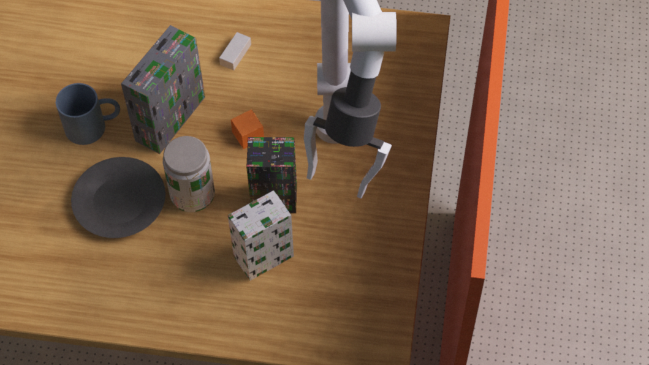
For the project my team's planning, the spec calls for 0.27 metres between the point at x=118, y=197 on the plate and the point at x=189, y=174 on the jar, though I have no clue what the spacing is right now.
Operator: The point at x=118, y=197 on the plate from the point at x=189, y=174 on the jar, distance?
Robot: About 0.2 metres, straight-line.
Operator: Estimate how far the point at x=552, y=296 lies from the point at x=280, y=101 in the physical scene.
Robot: Roughly 1.06 metres in a straight line.
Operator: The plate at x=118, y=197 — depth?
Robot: Maybe 2.47 metres.
